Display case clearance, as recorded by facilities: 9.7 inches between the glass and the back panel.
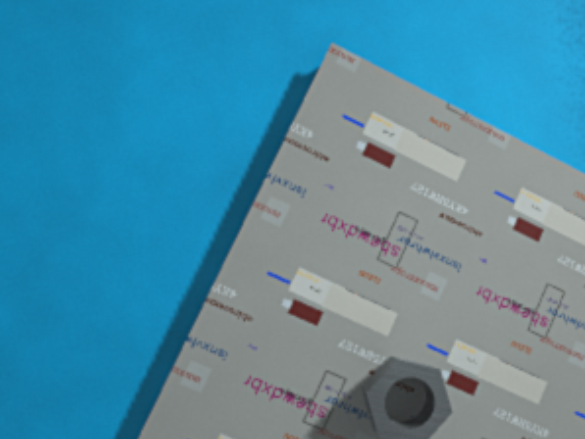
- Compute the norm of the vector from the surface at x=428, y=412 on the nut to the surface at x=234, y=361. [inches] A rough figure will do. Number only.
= 3
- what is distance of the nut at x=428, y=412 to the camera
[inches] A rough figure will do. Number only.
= 8
